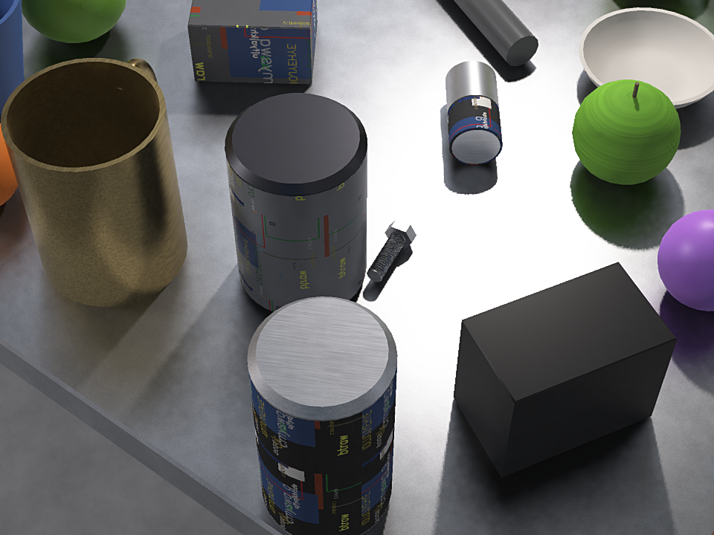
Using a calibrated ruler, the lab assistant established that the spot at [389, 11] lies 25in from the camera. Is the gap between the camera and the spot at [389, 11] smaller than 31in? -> Yes.
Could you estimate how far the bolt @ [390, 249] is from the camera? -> Roughly 20.7in.
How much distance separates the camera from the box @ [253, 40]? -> Roughly 22.9in.
